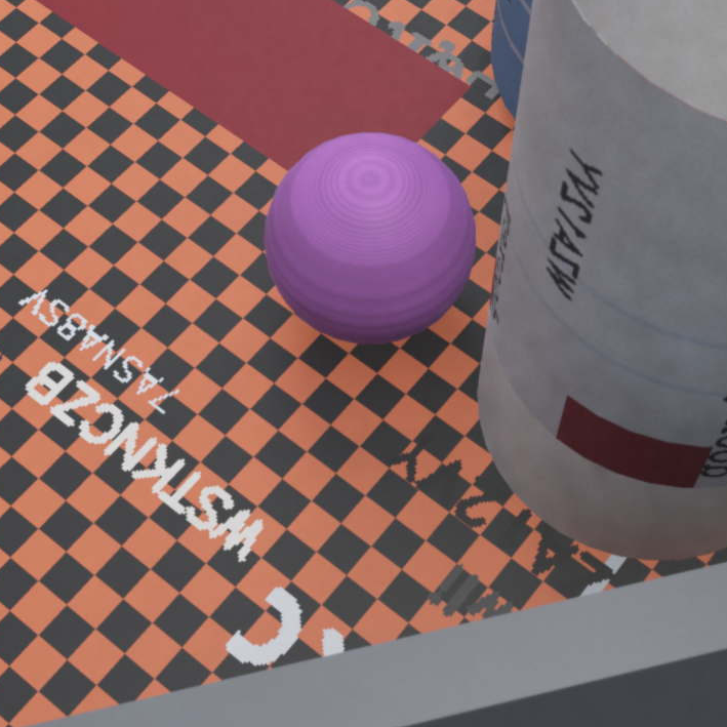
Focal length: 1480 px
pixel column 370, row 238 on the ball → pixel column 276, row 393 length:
5 cm
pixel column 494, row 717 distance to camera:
19 cm
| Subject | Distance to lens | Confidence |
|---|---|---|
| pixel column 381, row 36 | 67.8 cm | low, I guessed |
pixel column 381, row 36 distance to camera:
38.6 cm
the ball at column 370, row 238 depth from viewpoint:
30.6 cm
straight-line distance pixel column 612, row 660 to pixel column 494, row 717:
1.7 cm
